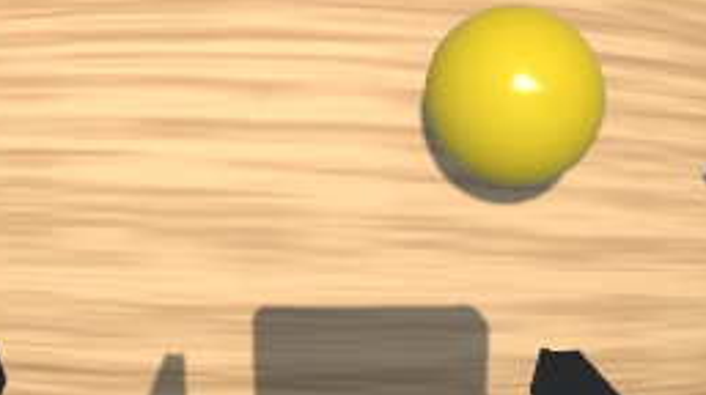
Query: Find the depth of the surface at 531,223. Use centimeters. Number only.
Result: 29.1
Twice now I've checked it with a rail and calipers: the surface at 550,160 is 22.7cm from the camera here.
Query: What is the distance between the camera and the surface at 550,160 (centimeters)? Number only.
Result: 22.7
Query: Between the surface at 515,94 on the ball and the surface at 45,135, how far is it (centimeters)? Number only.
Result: 18.3
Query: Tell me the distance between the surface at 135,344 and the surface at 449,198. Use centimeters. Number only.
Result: 14.4
